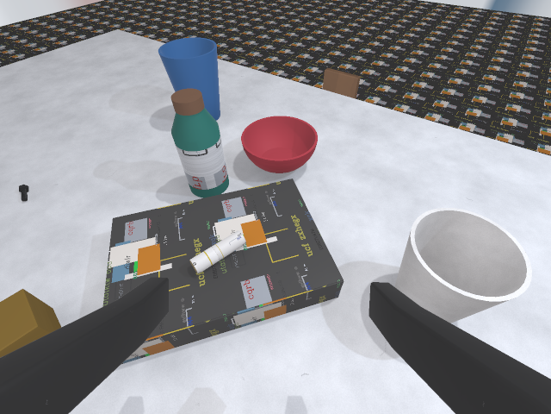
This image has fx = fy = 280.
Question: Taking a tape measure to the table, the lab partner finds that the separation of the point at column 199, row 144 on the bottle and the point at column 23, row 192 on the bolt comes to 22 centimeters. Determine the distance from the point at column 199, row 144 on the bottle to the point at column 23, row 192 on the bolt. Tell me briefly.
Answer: Straight line: 22 centimeters.

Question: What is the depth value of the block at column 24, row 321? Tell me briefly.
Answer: 18.8 centimeters from the camera.

